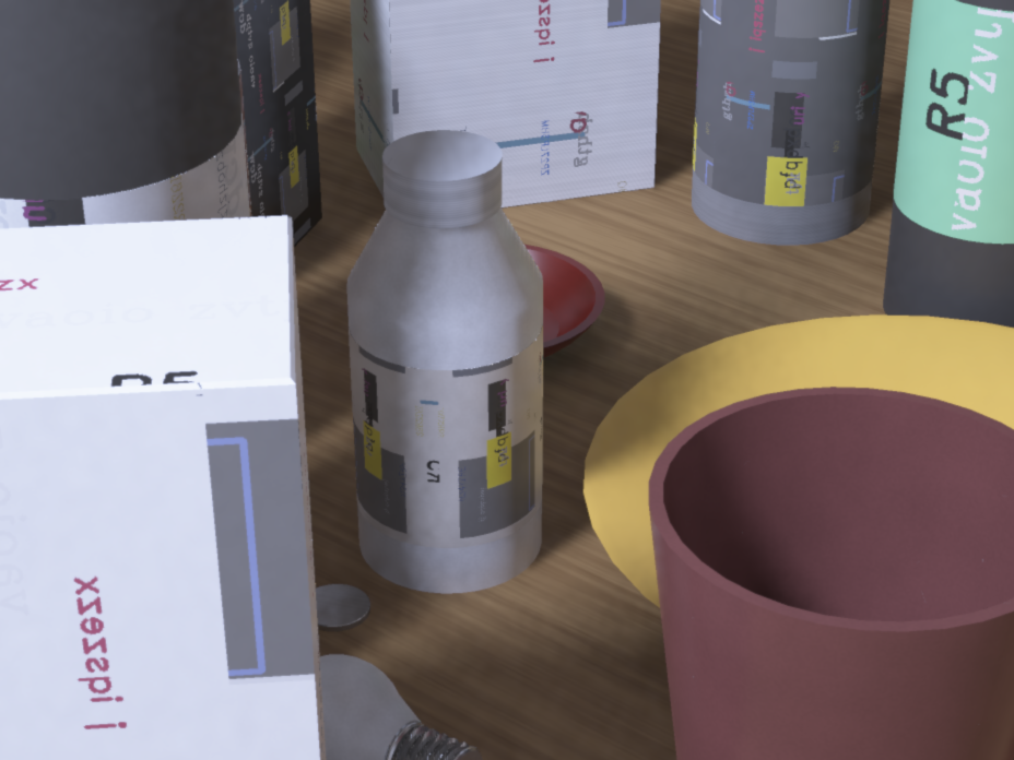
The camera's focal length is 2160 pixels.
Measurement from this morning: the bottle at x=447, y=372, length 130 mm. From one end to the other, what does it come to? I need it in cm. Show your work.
Actual size = 13.0 cm (as stated)
There's nothing to calculate: the length is 13.0 cm.
